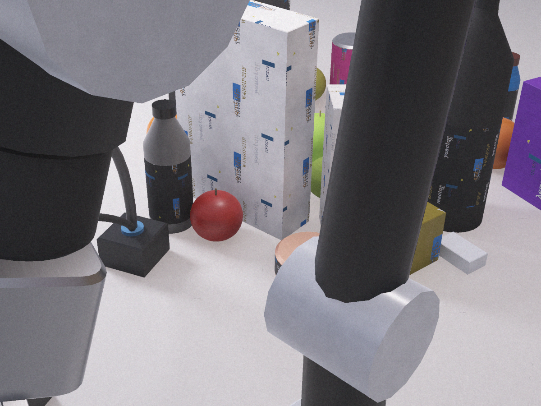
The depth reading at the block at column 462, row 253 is 937 millimetres.
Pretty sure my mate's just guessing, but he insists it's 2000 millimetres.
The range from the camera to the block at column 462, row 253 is 937 millimetres.
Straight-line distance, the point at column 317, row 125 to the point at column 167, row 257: 315 millimetres.
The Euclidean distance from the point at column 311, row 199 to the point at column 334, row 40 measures 357 millimetres.
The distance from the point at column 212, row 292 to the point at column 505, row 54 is 446 millimetres.
